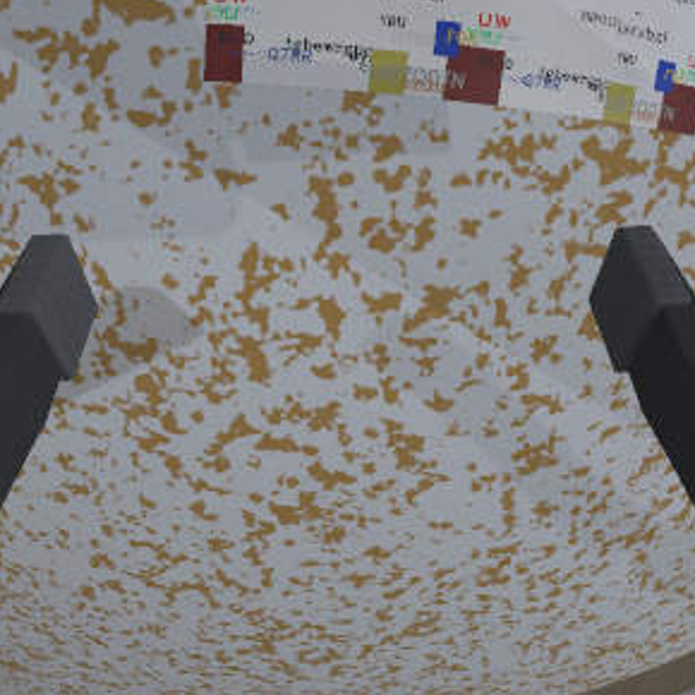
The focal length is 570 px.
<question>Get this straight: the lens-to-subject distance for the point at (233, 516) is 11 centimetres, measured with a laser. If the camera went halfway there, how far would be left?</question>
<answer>5.5 centimetres</answer>
